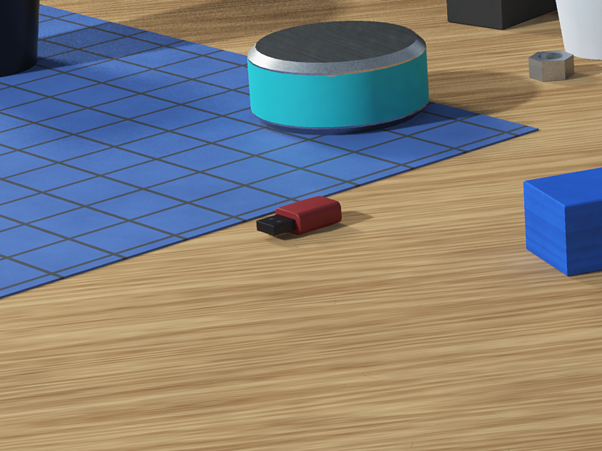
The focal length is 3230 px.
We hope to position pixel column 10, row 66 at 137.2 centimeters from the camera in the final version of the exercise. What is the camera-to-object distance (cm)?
~164.7 centimeters
